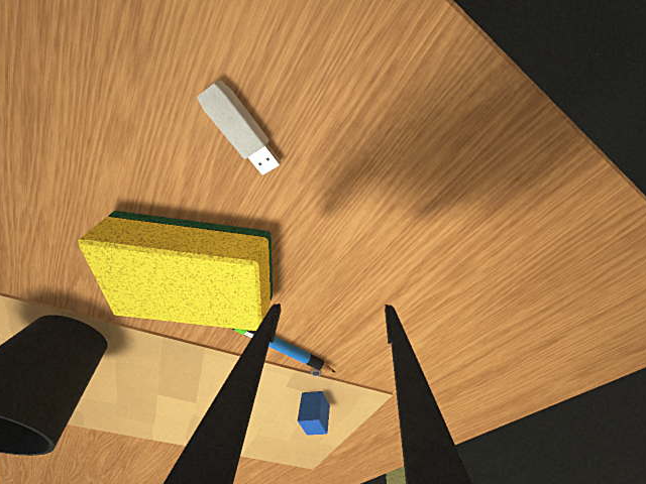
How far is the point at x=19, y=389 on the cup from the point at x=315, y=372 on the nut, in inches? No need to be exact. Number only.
8
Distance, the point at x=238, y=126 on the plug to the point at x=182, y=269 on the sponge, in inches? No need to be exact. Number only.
3
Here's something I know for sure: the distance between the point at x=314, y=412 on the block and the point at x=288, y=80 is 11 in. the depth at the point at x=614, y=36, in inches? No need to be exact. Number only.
24
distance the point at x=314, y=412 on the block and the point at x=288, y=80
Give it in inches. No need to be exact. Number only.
11
